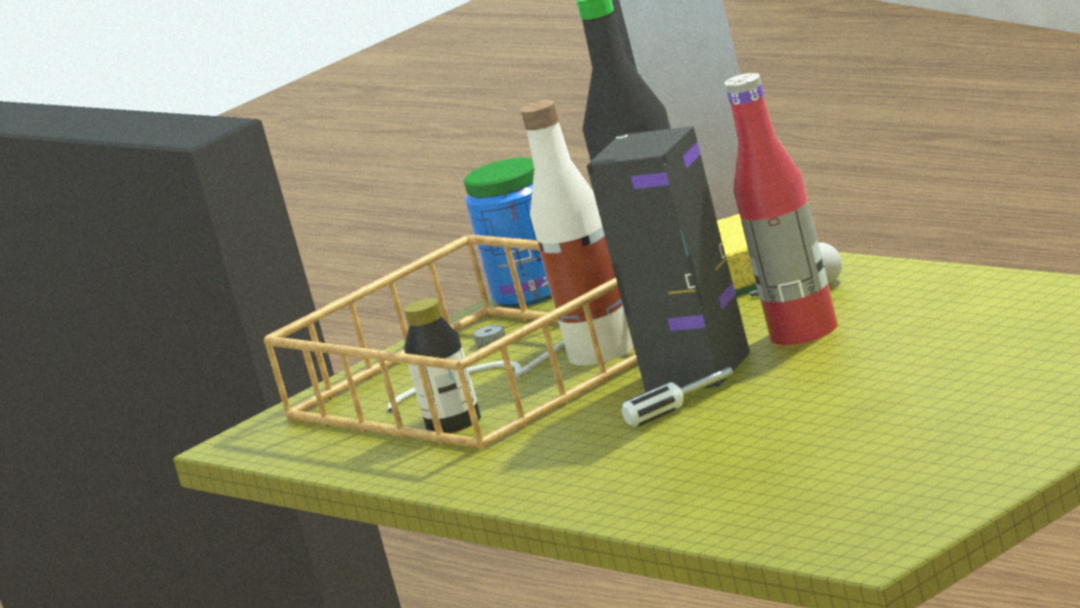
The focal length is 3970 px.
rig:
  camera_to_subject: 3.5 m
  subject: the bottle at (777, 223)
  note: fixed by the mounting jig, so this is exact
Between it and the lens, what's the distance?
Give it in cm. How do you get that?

Distance = 350.0 cm (your figure)
So the depth is 350.0 cm.
